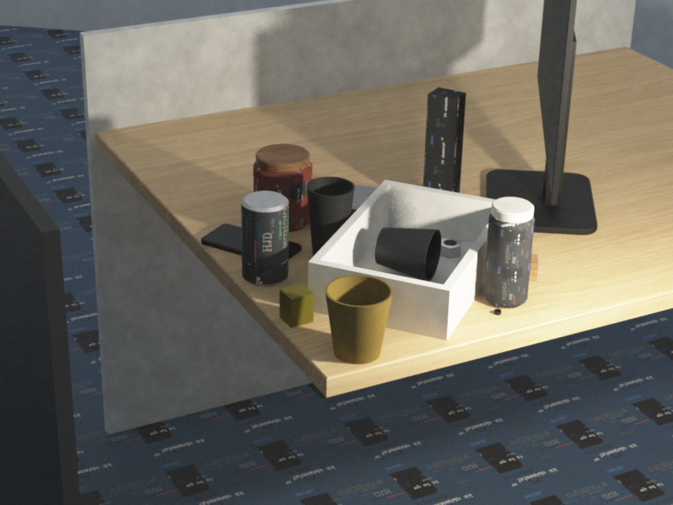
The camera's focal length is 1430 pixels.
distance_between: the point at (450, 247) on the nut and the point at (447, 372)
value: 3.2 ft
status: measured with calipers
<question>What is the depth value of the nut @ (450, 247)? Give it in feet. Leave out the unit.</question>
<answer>6.8</answer>
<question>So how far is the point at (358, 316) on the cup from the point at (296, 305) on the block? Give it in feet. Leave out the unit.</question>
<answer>0.5</answer>
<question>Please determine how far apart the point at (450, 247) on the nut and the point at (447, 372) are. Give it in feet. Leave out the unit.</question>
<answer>3.2</answer>
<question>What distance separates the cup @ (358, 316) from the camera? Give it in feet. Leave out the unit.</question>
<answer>5.8</answer>
